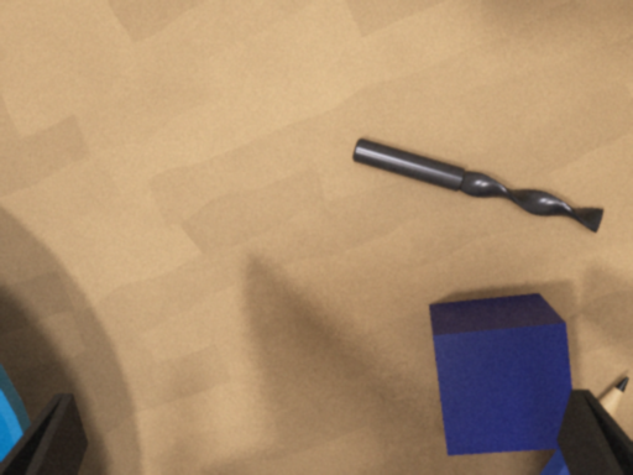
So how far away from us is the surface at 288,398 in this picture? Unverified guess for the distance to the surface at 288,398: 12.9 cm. The camera sees the surface at 288,398 at a depth of 18.1 cm.
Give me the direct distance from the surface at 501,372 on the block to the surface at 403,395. In the real scene, the surface at 501,372 on the block and the surface at 403,395 are separated by 4 cm, point to point.
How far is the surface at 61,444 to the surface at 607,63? As the crow flies, the surface at 61,444 to the surface at 607,63 is 14.7 cm.
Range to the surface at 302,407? The camera sees the surface at 302,407 at a depth of 18.1 cm.
